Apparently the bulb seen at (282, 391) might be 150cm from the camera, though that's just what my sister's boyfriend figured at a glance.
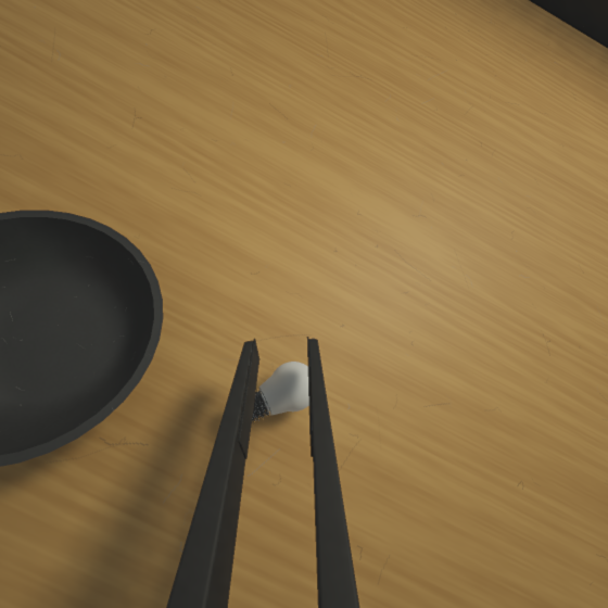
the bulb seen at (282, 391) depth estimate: 11cm
